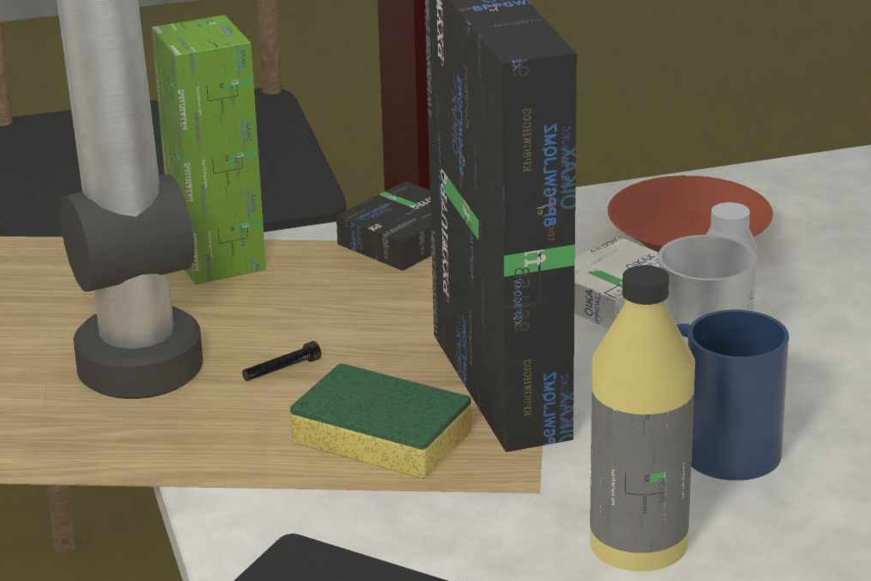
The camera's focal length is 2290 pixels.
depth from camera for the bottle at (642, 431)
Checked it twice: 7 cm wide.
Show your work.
Real size = 7.0 cm (given)
Opposite edges: (592, 416), (693, 419)
Apparent size = √((693 - 592)² + (419 - 416)²) = 101 px
Distance = focal length × real size / apparent size = 2290 × 7.0 / 101 = 158.7 cm
